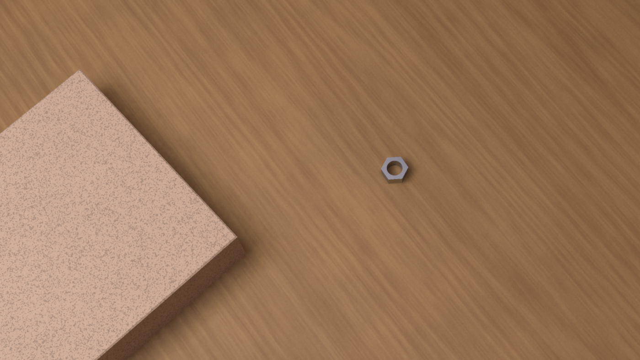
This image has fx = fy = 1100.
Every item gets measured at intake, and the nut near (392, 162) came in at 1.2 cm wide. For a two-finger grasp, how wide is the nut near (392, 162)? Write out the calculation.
True span: about 1.2 cm (as stated)
There's nothing to calculate: the width is 1.2 cm.
